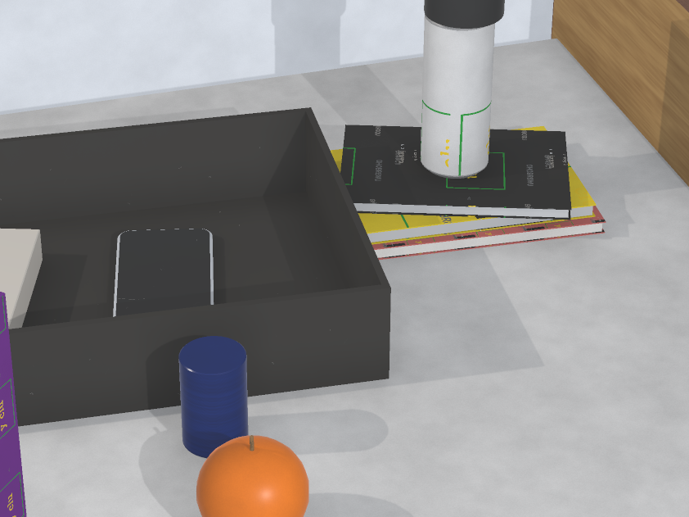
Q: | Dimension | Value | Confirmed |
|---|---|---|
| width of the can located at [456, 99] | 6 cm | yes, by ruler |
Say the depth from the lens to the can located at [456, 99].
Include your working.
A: Real span ≈ 6.0 cm (from the question)
Edges: (422, 95), (491, 98)
Span in the image = √((491 − 422)² + (98 − 95)²) = 69 px
Focal length ≈ 2060 px
Distance from the camera = focal length × real span / span in the image = 2060 × 6.0 / 69 = 179.1 cm
